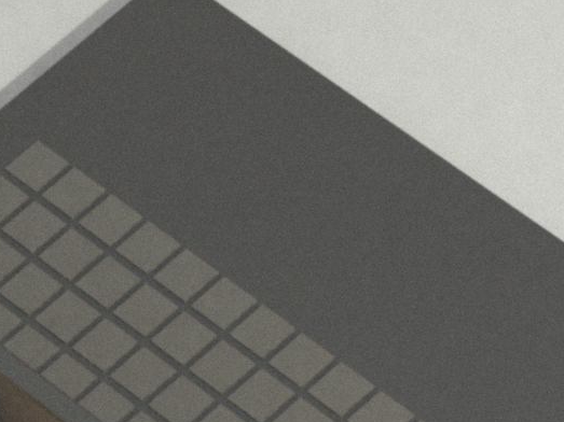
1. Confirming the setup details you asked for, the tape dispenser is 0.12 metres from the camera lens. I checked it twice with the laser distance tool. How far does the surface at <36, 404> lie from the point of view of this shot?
About 1.56 metres from the camera.
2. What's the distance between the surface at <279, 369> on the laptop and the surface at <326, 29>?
About 0.16 metres, straight-line.
